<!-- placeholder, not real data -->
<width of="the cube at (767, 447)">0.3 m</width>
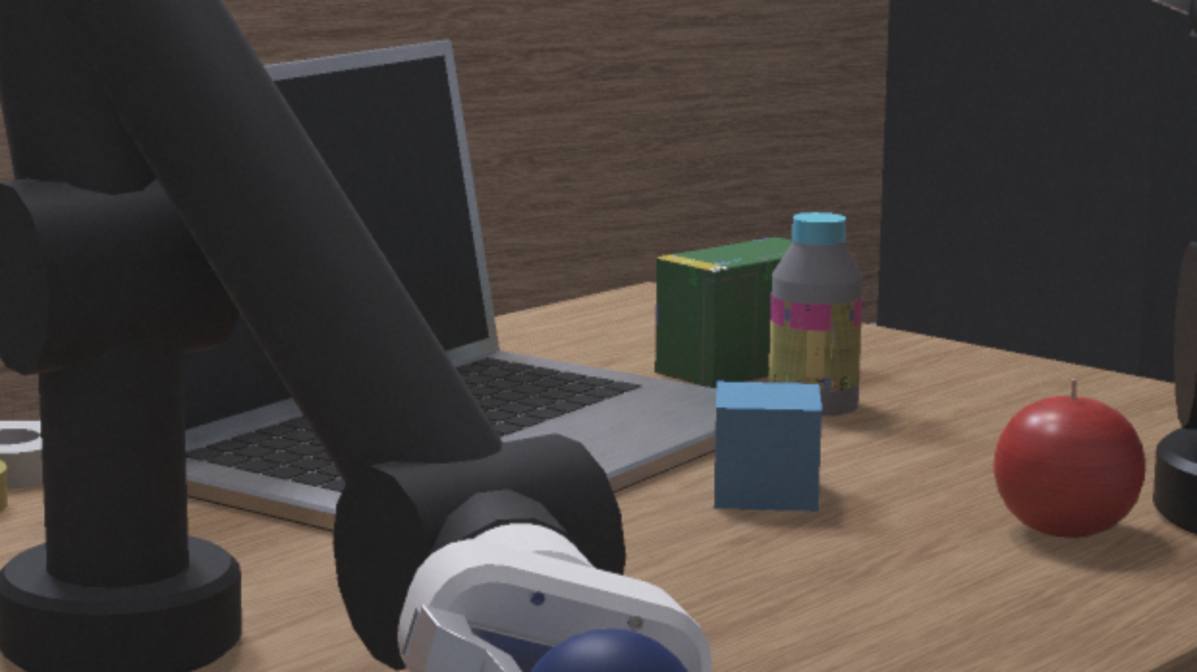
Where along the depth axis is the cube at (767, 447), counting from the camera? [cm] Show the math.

Real size ≈ 5.2 cm
Opposite edges: (715, 445), (819, 447)
Apparent size = √((819 - 715)² + (447 - 445)²) = 104 px
Focal length ≈ 2490 px
Distance from the camera = focal length · real size / apparent size = 2490 · 5.2 / 104 = 124.5 cm
